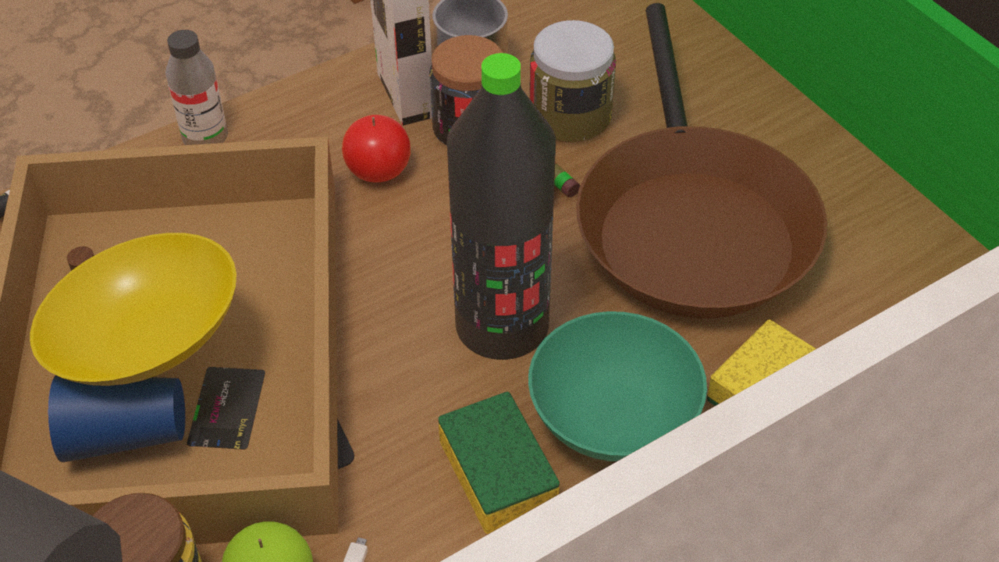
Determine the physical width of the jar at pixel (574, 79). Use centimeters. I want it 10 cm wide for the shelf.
8.5
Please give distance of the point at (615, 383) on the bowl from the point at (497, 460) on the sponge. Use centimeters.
15.2
